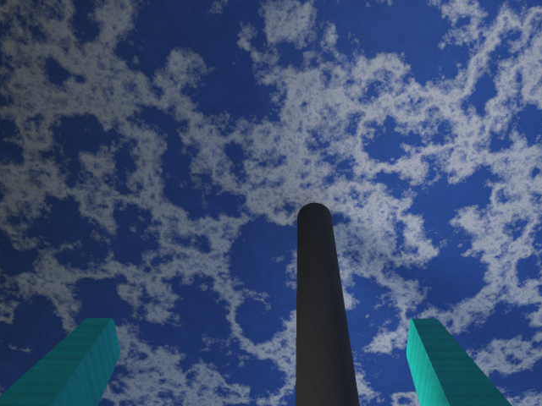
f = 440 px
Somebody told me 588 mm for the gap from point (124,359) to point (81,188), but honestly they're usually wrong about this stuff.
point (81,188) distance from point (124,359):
582 mm
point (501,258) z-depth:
1167 mm
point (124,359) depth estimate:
1394 mm
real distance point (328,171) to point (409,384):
776 mm
